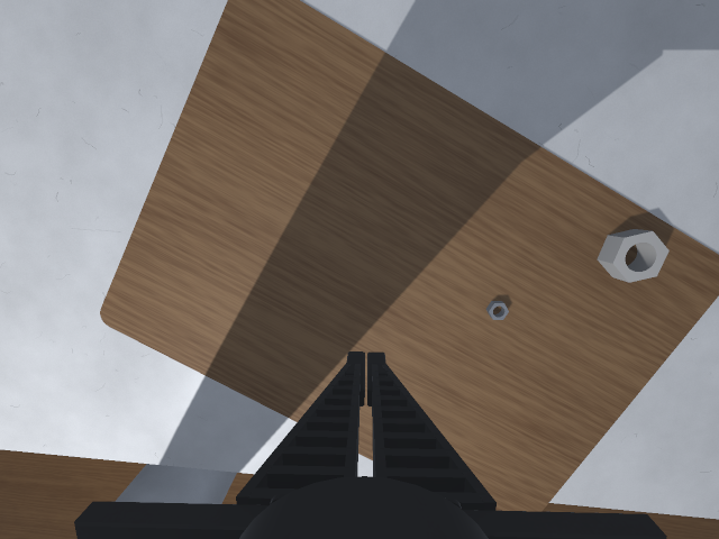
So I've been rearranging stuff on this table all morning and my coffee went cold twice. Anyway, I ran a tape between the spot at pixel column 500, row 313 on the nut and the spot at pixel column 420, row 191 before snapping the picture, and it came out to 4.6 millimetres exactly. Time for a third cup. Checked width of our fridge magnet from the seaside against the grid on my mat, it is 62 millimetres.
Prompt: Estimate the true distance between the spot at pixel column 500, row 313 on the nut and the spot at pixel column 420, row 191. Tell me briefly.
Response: 4.6 millimetres can't be right. It looks like about 110 millimetres.

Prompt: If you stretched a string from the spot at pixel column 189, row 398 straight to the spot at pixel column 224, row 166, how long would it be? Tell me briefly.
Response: About 191 millimetres, straight-line.

